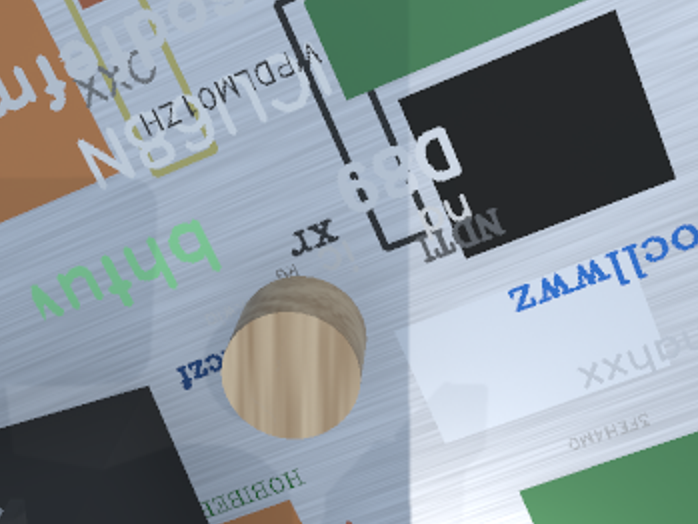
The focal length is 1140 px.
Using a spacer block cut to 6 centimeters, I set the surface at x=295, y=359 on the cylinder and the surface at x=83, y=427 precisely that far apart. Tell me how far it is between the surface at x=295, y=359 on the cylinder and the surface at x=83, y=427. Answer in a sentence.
The straight-line distance between the surface at x=295, y=359 on the cylinder and the surface at x=83, y=427 is 6 centimeters.
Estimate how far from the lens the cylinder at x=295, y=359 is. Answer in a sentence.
The camera is separated from the cylinder at x=295, y=359 by 26.6 centimeters.
